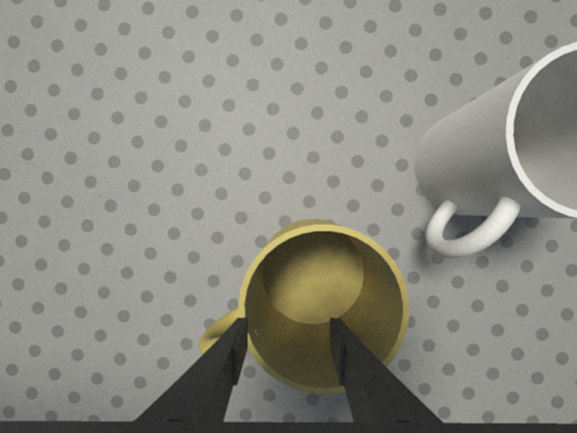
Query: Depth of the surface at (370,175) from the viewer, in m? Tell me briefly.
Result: 0.242 metres from the camera.
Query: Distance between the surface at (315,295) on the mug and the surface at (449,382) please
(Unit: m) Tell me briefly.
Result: Around 0.122 metres, point to point.
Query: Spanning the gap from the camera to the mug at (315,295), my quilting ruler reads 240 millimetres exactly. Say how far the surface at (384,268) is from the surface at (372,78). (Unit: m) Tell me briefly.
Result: 0.148 metres
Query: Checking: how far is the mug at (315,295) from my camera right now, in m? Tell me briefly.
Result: It's 0.24 metres away.
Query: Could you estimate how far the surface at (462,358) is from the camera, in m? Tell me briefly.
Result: That's 0.243 metres.
